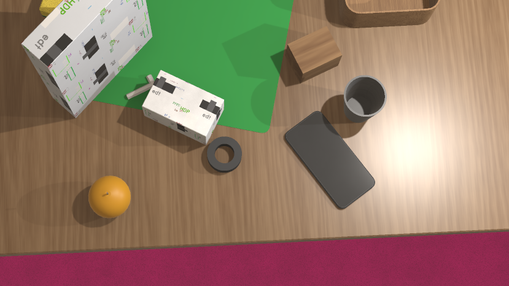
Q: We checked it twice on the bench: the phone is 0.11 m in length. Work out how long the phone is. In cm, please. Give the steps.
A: Actual size ≈ 11.0 cm (your figure)
There's nothing to calculate: the length is 11.0 cm.
